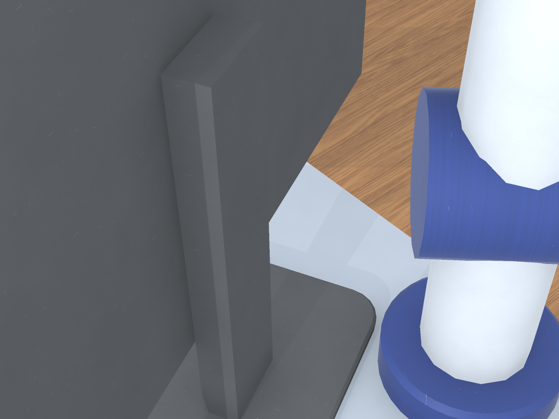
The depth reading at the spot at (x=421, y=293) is 24.2 inches.
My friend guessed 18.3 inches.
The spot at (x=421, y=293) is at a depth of 24.2 inches.
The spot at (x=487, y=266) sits 19.2 inches from the camera.
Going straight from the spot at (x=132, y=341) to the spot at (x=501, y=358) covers 9.3 inches.
